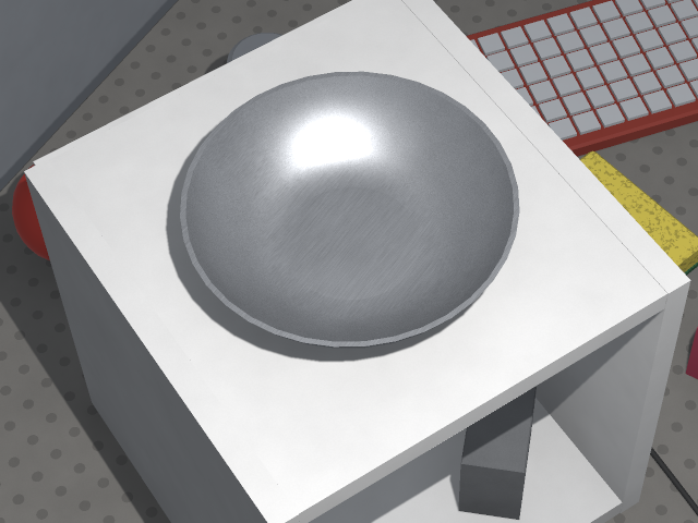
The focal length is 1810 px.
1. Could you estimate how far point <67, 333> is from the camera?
Close to 1.265 meters.
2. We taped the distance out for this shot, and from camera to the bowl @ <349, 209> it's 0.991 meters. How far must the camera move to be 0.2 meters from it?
That would be 0.791 meters.
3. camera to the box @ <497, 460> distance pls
It's 1.109 meters away.
